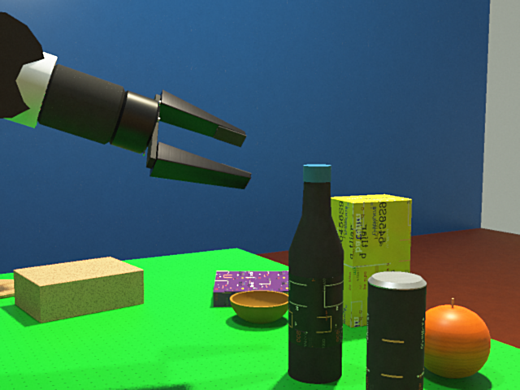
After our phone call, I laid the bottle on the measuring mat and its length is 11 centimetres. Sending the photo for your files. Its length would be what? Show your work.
Real size ≈ 11.0 cm (as stated)
No estimate is needed, so the answer is 11.0 cm.
